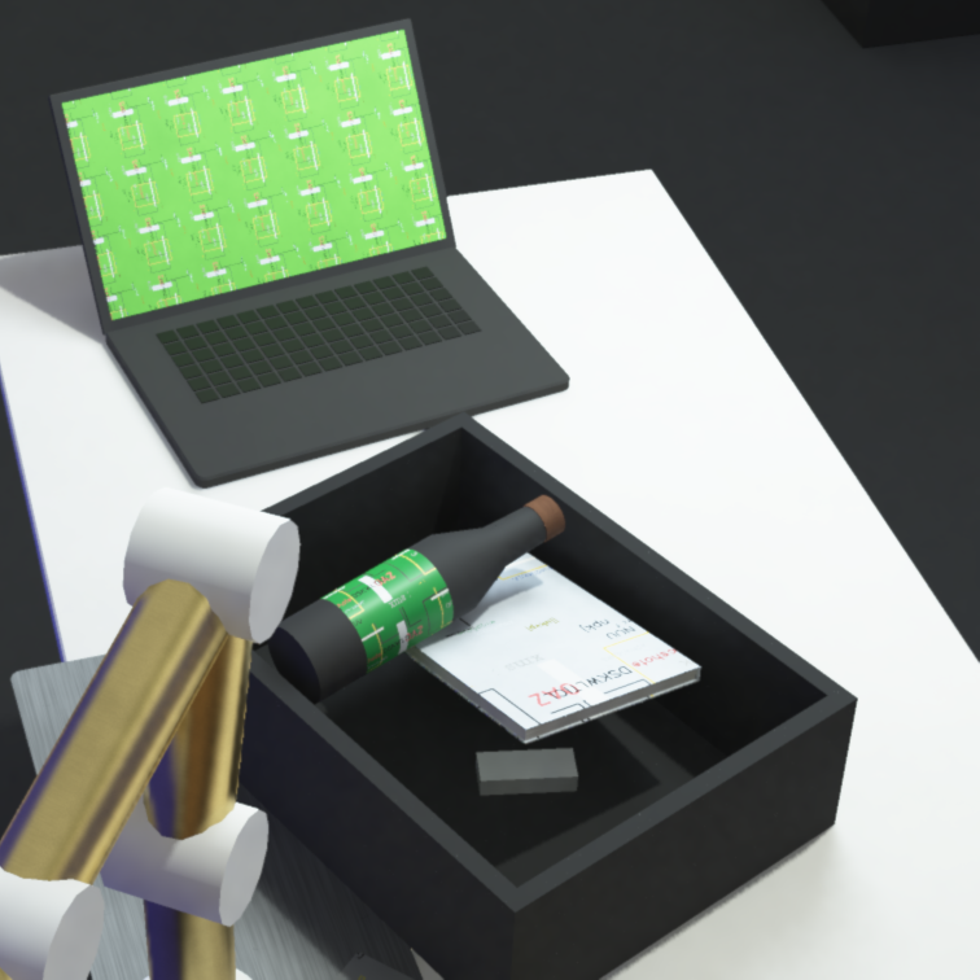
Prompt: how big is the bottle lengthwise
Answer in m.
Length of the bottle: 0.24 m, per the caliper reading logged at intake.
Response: 0.24 m

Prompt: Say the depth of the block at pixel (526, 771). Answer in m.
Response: approx. 1.69 m

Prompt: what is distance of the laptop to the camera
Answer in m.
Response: approx. 2.18 m

